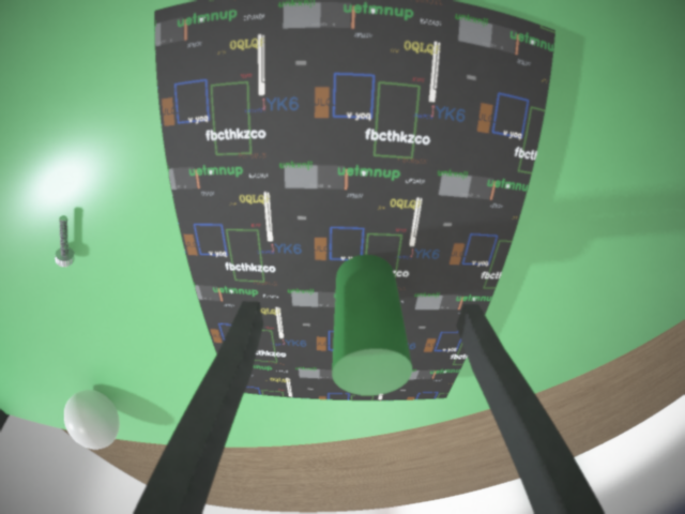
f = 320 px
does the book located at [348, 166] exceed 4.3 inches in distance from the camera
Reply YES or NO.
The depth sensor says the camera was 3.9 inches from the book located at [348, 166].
NO.

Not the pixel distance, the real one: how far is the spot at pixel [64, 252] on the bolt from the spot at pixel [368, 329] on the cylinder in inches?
6.5

